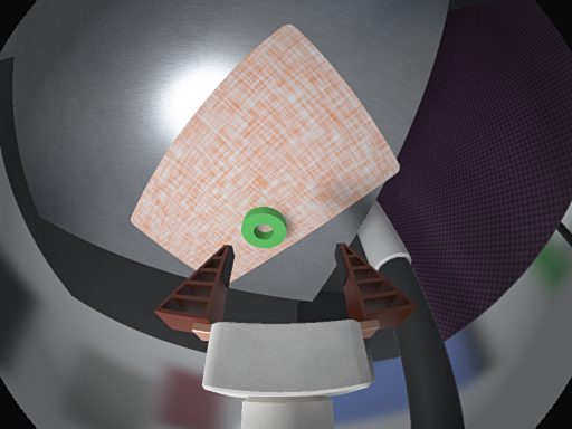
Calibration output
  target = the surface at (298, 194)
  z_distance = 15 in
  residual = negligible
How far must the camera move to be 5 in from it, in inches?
10
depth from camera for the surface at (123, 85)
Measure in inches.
9.5
